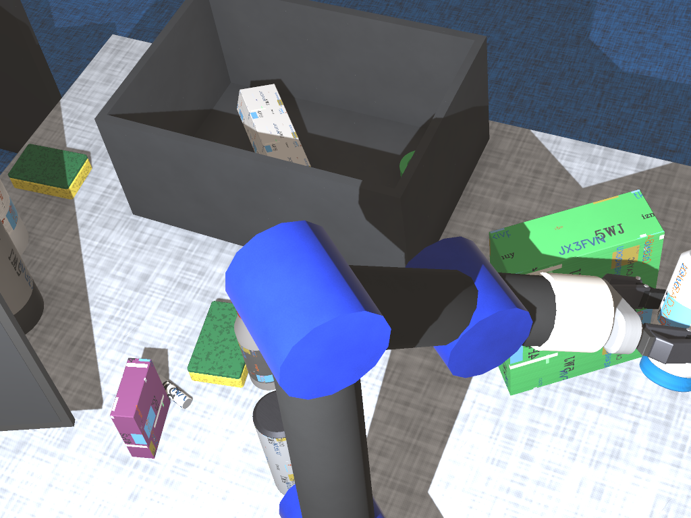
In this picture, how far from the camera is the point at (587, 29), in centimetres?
approx. 280.2 centimeters
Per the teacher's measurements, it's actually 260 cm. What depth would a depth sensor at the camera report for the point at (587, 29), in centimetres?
260 centimeters
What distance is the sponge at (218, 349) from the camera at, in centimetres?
approx. 118.9 centimeters
